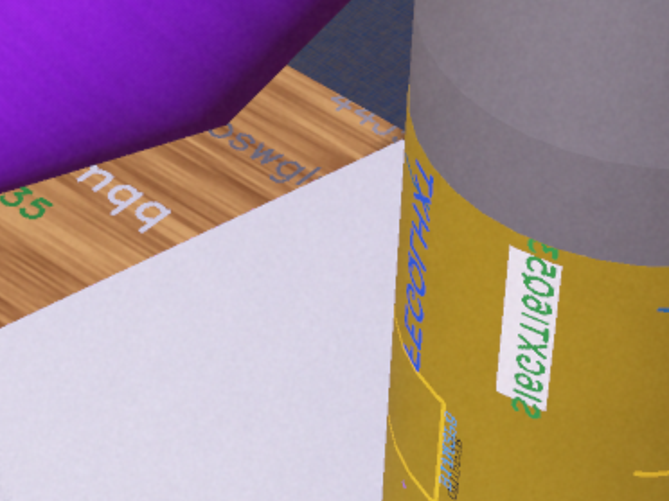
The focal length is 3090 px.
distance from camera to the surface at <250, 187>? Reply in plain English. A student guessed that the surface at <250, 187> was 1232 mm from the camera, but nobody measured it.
I'd say 997 mm.
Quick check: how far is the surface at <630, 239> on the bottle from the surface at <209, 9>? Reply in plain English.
It's about 245 mm.
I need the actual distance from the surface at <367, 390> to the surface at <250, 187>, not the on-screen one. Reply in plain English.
About 464 mm, straight-line.
